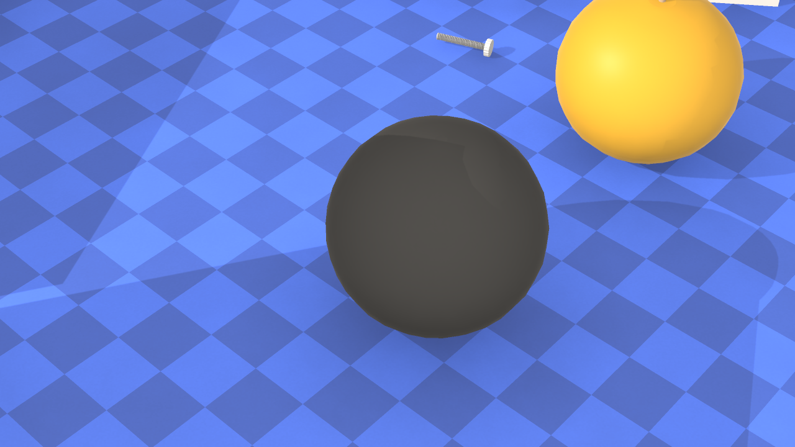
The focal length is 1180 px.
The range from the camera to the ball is 12.6 inches.
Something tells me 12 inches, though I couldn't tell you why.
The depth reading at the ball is 12.6 inches.
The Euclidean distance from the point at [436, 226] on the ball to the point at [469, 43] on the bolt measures 6.9 inches.
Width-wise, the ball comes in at 2.5 inches.
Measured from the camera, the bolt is 18.8 inches away.
